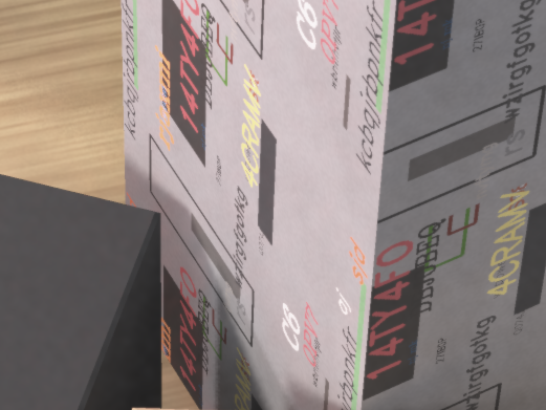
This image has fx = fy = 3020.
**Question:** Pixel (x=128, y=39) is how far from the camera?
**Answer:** Estimated at 518 millimeters.

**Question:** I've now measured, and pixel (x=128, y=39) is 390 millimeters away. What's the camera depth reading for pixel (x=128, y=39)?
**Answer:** The depth is 390 millimeters.

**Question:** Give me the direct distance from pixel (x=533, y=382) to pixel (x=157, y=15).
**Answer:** 66 millimeters

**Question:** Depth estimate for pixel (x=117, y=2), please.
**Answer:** 473 millimeters from the camera.

